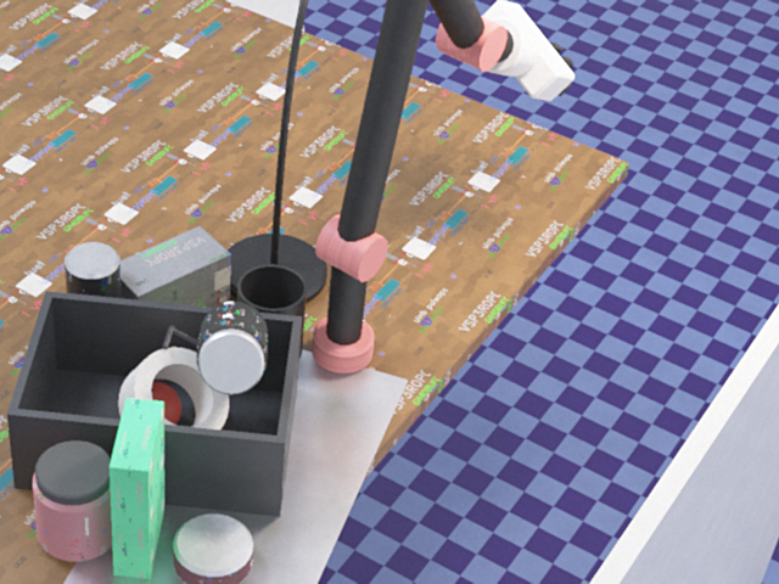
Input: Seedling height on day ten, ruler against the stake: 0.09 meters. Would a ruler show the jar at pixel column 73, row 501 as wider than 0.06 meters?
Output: Yes
